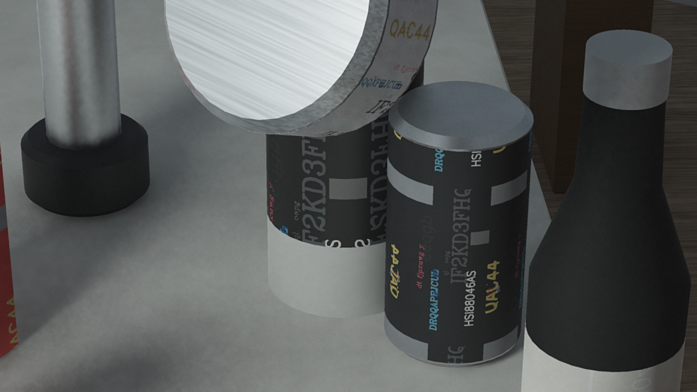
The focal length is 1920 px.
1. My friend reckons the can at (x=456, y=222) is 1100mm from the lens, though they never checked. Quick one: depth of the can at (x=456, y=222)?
863mm
